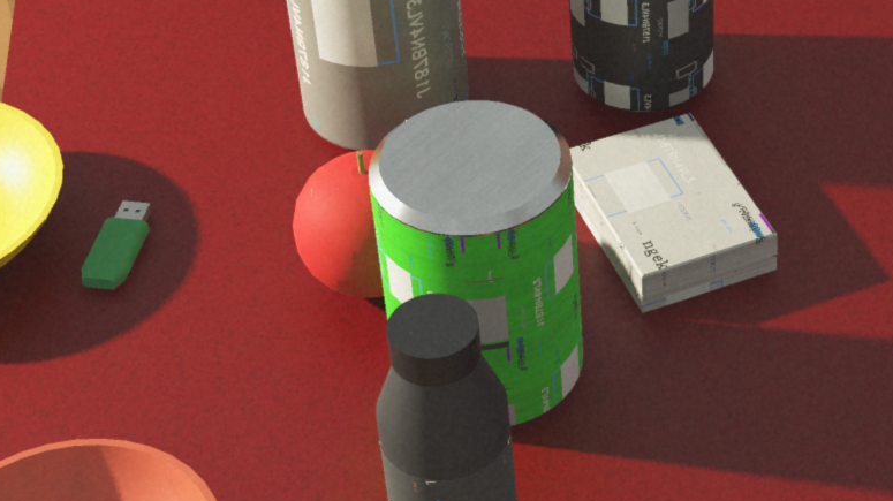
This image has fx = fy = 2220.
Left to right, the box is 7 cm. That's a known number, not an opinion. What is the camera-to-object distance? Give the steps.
Real span ≈ 7.0 cm (as stated)
Edges: (594, 234), (741, 186)
Span in the image = sqrt((741 - 594)^2 + (234 - 186)^2) = 155 px
Distance = focal length * real span / span in the image = 2220 * 7.0 / 155 = 100.3 cm
